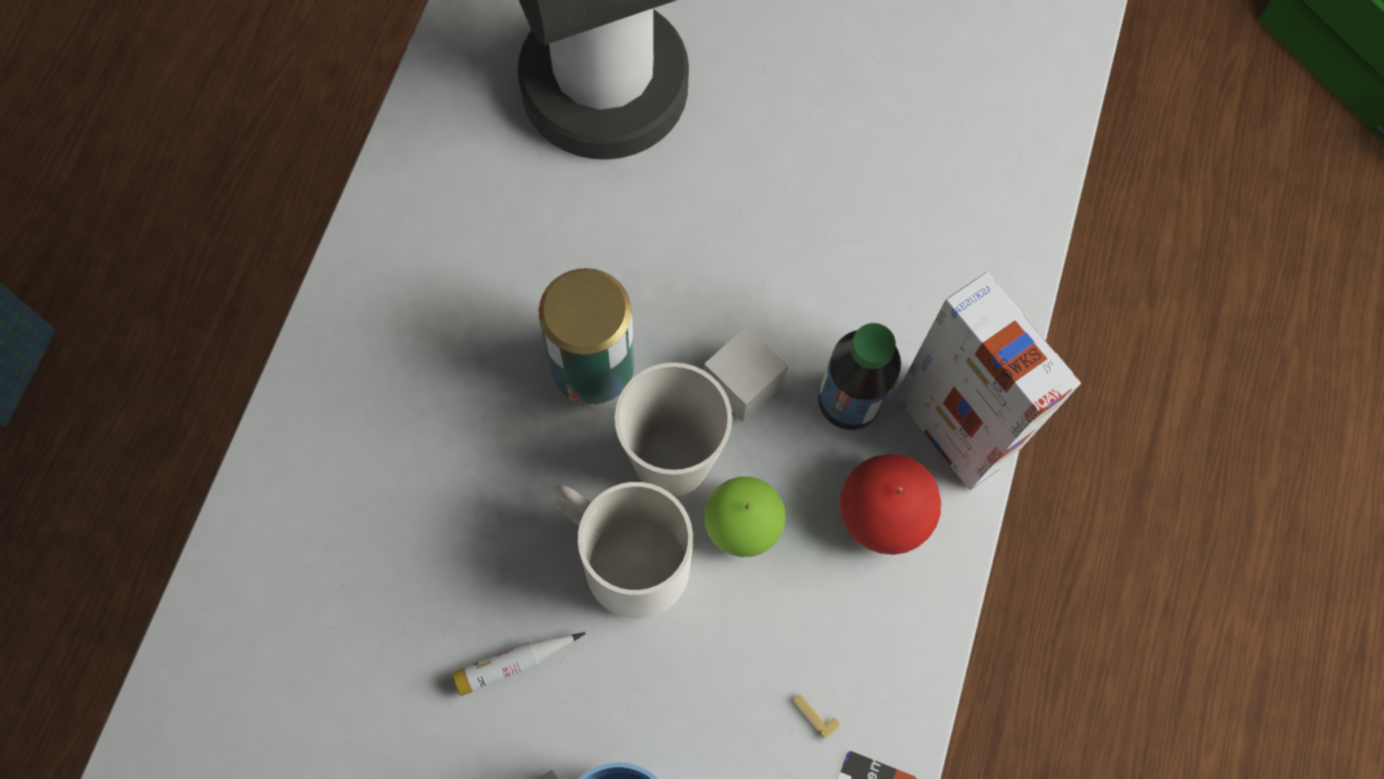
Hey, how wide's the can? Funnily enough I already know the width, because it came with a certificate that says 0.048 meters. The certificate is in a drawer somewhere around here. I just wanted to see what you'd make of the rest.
It's 0.048 meters, as stated.
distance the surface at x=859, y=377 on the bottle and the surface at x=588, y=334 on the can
I get 0.152 meters.
